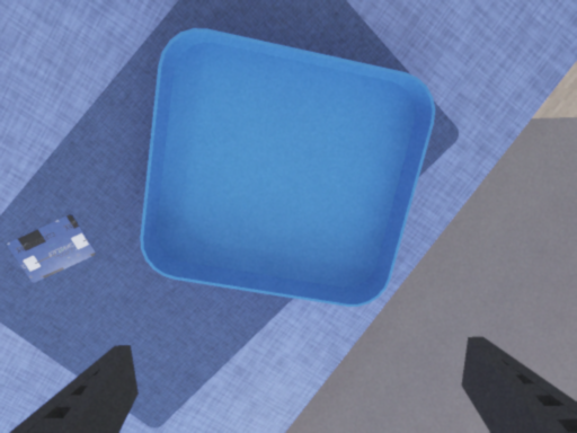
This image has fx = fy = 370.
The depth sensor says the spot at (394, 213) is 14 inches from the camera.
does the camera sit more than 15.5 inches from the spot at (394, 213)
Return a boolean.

false

